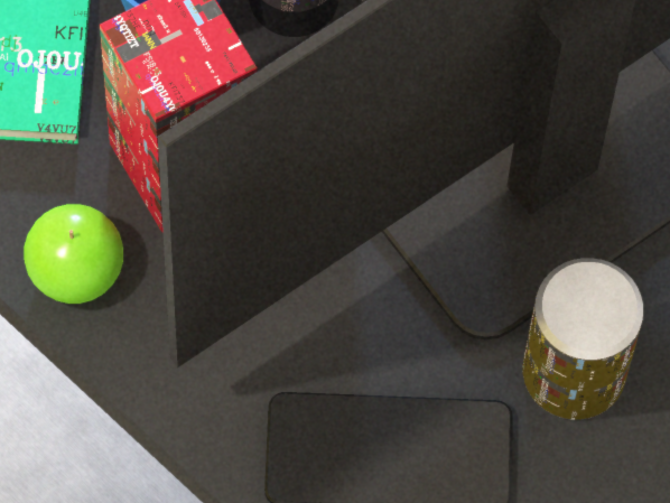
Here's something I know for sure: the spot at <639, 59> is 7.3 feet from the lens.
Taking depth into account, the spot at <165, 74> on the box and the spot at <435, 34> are 0.7 feet apart.
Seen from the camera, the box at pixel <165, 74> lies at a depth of 6.7 feet.
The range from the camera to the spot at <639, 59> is 7.3 feet.
